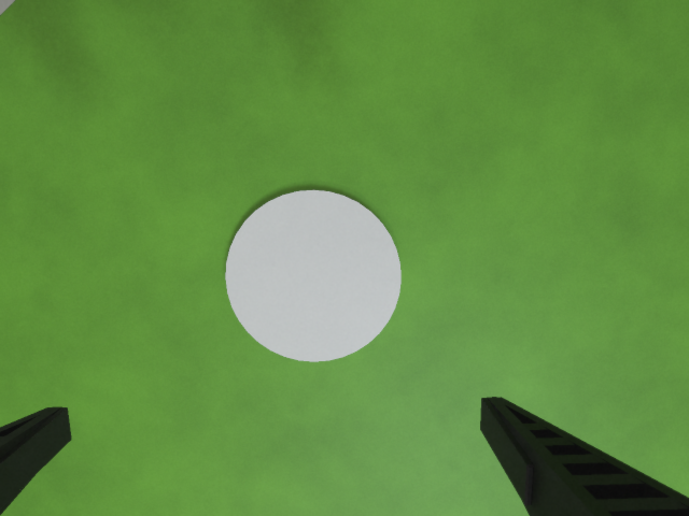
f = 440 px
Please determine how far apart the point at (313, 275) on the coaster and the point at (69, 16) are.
18 cm

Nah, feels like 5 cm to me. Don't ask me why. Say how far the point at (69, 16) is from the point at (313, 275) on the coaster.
18 cm

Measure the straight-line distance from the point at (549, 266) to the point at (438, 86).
12 cm

